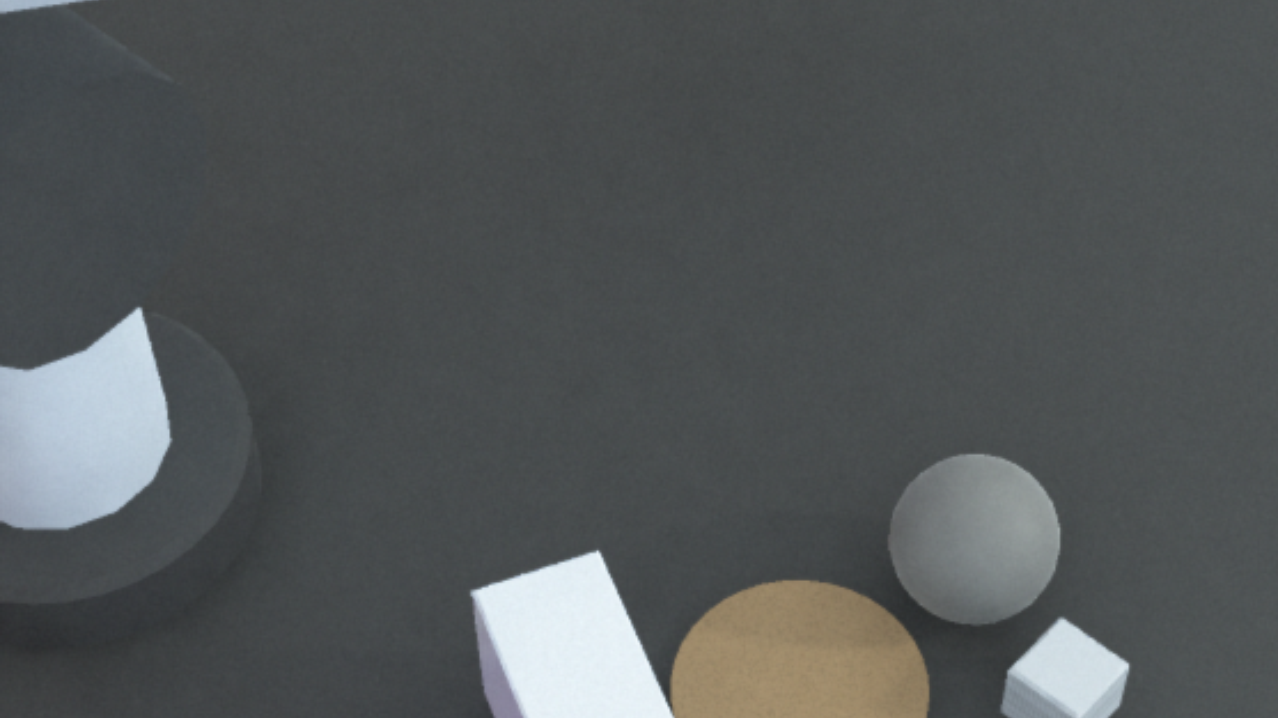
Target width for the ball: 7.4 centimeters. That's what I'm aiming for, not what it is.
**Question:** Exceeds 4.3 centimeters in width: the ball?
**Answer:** yes

